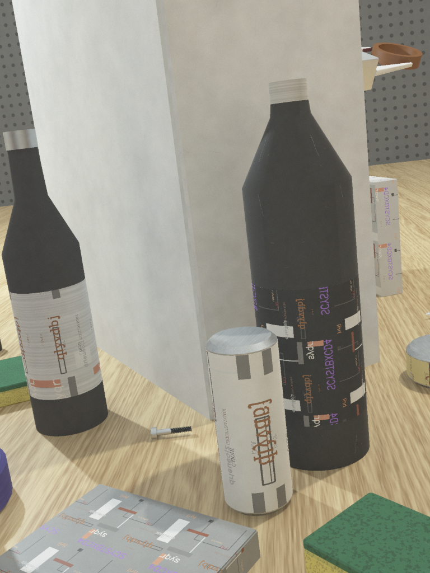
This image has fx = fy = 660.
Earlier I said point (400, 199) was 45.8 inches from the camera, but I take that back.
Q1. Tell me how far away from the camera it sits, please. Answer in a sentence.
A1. Point (400, 199) sits 77.6 inches from the camera.

